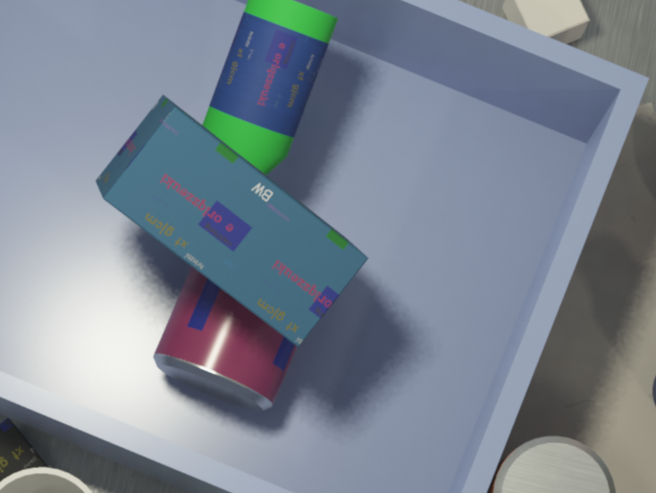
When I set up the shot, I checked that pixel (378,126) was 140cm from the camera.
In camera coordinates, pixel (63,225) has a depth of 137.7cm.
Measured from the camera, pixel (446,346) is 137cm away.
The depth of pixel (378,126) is 140cm.
